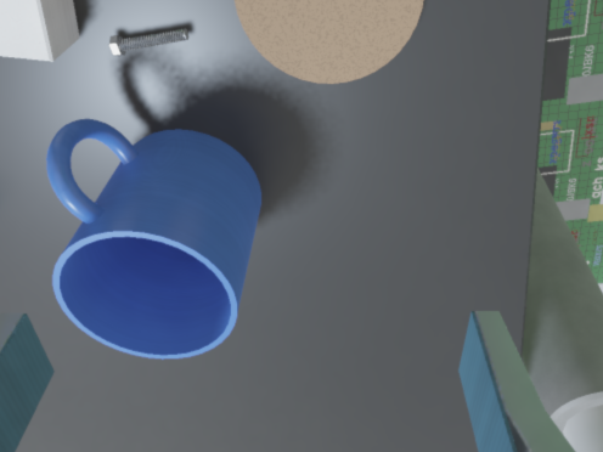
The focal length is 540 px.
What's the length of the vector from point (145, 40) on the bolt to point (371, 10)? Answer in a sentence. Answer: My estimate is 11.3cm.
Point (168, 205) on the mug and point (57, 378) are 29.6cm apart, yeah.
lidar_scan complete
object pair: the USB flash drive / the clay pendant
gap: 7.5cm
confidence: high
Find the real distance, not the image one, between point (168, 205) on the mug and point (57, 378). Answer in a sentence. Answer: I'll go with the given 29.6cm.
